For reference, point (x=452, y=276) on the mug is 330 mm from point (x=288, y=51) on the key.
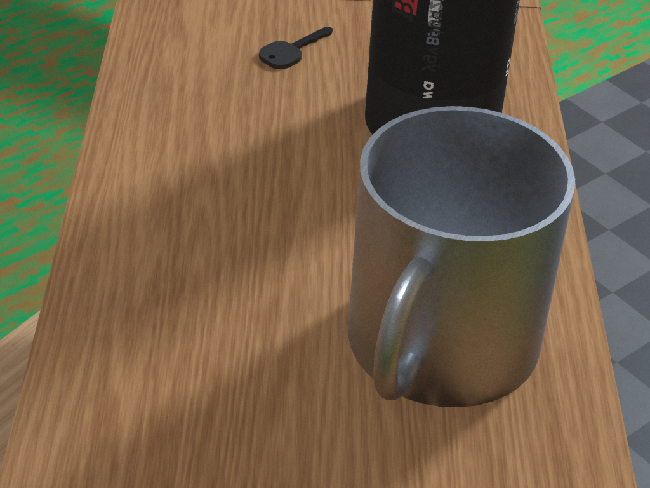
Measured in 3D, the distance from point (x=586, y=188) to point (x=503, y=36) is 553 mm.
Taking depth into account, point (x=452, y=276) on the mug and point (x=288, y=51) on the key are 330 mm apart.
